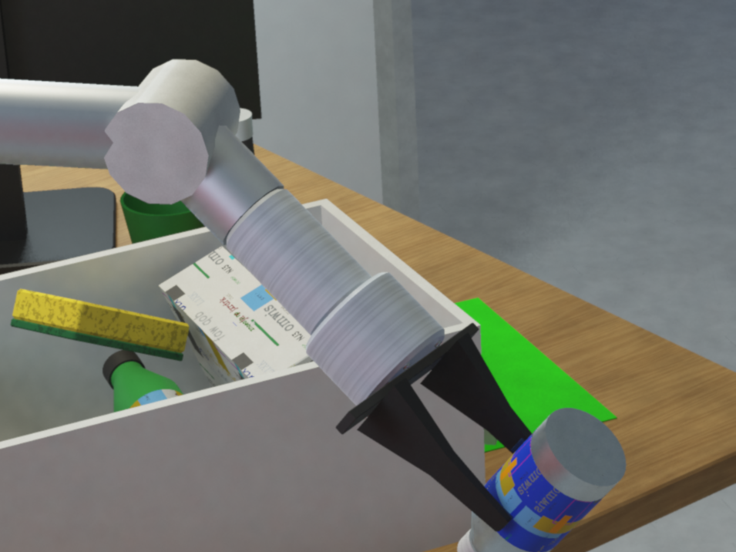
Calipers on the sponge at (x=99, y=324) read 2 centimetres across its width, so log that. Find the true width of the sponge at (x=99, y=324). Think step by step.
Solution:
Real size = 2.0 cm (your figure)
No estimate is needed, so the answer is 2.0 cm.
